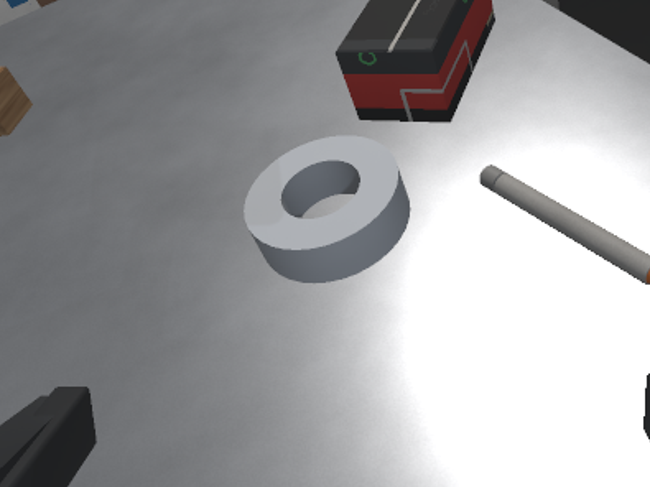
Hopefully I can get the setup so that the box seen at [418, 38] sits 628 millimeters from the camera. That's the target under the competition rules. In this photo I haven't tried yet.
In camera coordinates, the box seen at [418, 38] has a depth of 304 millimeters.
